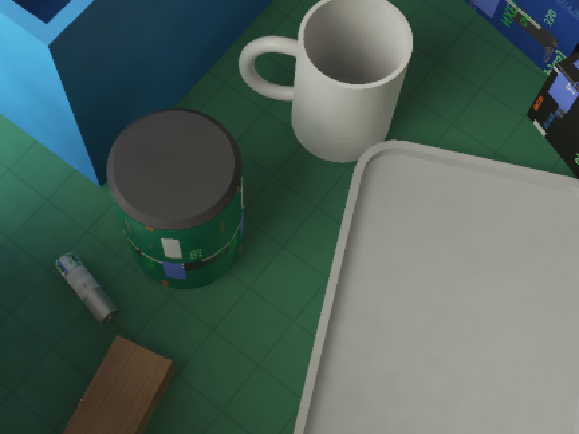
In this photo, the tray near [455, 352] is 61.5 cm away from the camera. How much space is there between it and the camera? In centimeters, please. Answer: 61.5 cm
